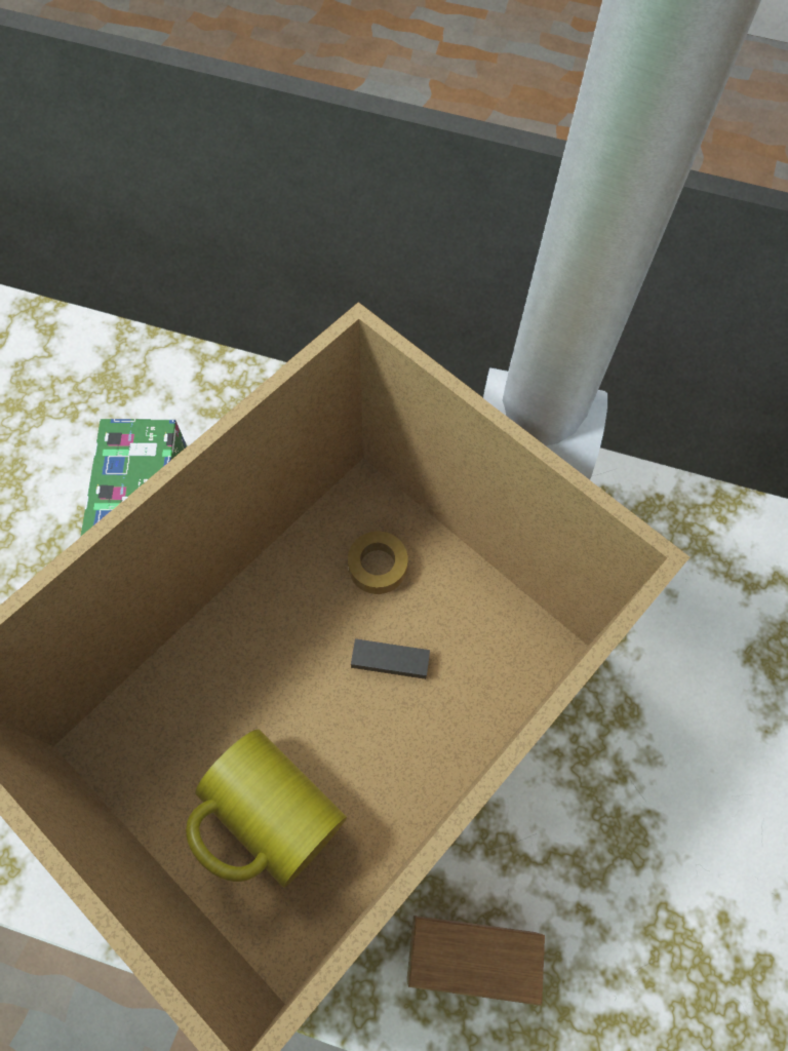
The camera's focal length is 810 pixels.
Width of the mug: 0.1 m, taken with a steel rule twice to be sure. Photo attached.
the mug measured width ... 0.1 m
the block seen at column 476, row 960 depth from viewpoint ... 0.578 m
